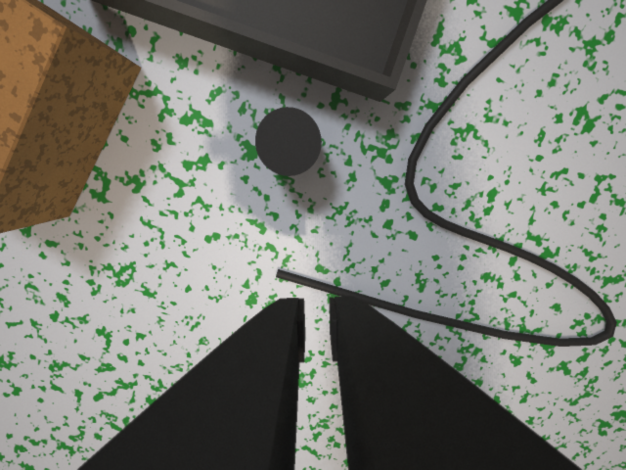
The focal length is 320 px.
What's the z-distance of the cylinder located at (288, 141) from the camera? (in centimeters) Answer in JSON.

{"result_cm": 14.2}

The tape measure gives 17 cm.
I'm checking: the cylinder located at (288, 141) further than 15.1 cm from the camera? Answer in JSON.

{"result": true}

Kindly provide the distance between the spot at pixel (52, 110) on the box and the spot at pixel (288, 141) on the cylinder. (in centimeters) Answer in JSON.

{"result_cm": 11.6}

